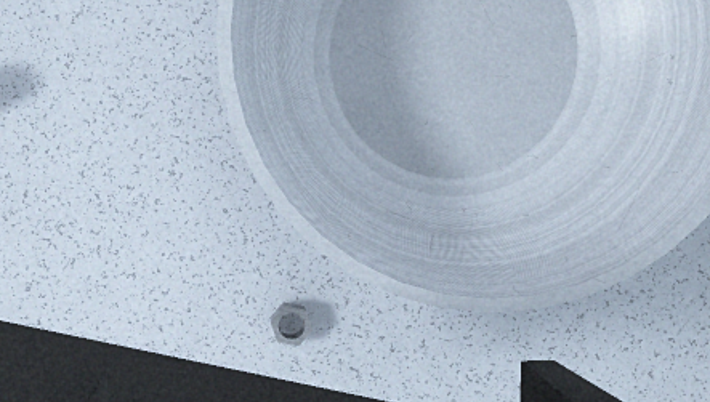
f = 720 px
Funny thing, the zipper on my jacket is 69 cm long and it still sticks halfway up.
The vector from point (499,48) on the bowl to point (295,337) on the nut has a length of 9 cm.
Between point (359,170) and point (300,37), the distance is 4 cm.
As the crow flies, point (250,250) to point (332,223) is 3 cm.
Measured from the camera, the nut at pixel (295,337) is 19 cm away.
